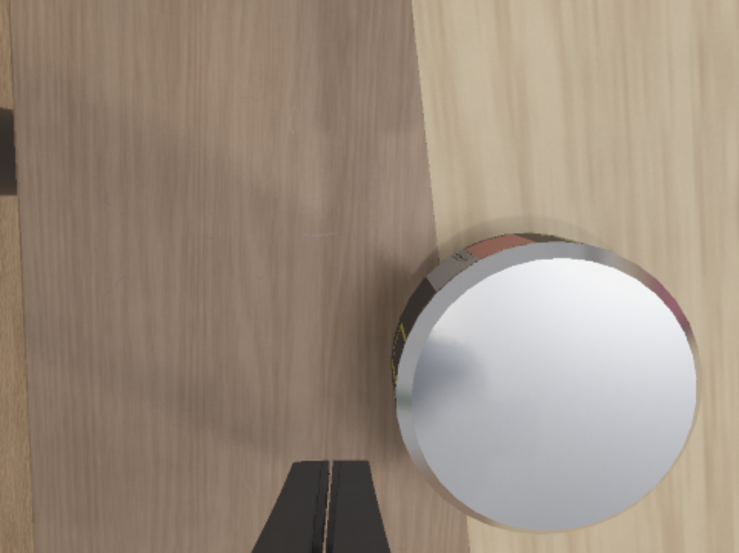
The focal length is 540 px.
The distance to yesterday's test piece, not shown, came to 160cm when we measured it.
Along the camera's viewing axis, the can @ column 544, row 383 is 14.7cm out.
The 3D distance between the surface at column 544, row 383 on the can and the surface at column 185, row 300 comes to 11.5cm.
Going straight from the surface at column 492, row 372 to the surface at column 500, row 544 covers 8.4cm.
